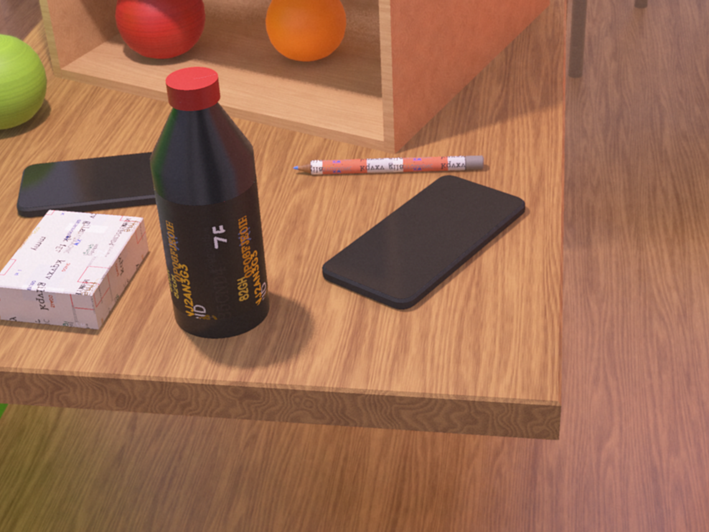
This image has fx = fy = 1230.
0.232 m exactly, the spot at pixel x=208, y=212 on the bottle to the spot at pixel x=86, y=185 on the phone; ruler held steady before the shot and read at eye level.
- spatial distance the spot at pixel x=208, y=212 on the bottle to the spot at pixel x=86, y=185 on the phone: 0.232 m.
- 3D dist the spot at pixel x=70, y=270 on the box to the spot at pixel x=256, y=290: 0.124 m.
